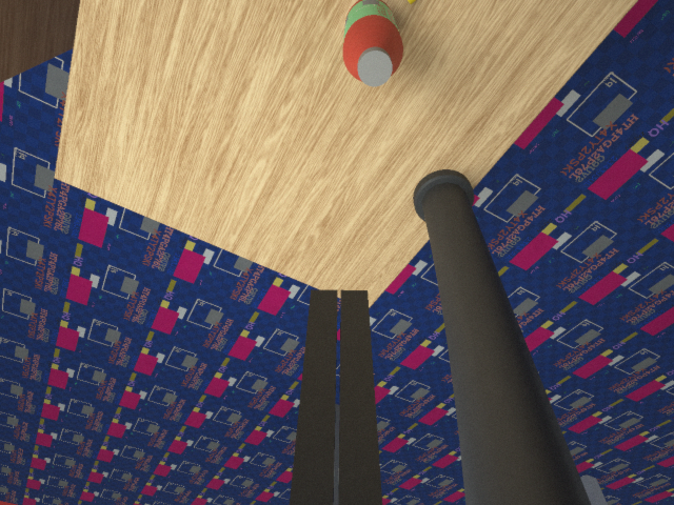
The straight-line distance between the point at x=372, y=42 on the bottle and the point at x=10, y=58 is 750 millimeters.
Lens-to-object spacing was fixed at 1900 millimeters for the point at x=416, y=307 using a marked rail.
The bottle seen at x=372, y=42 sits 380 millimeters from the camera.
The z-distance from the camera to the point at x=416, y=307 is 1900 millimeters.
